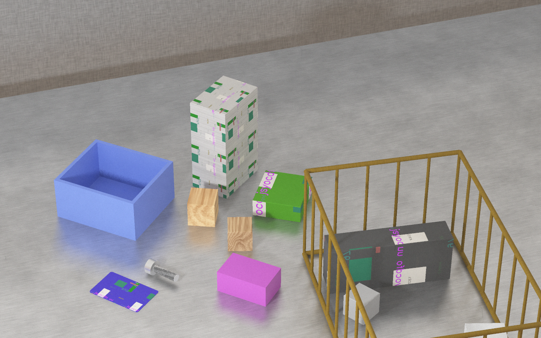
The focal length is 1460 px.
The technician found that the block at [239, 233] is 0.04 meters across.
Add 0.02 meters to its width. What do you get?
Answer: 0.06 meters.
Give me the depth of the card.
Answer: 2.32 meters.
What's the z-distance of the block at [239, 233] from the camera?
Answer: 2.39 meters.
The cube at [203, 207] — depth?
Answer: 2.44 meters.
